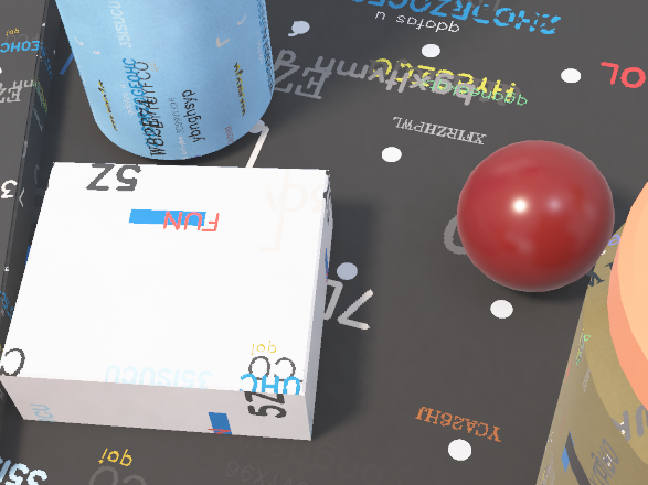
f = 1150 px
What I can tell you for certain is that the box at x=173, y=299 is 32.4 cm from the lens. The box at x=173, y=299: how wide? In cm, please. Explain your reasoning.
Depth = 32.4 cm (from the question)
Edge pixels: (21, 283), (324, 305)
Size in the image = sqrt((324 - 21)^2 + (305 - 283)^2) = 304 px
True size = depth * size in the image / focal length = 32.4 * 304 / 1150 = 8.6 cm
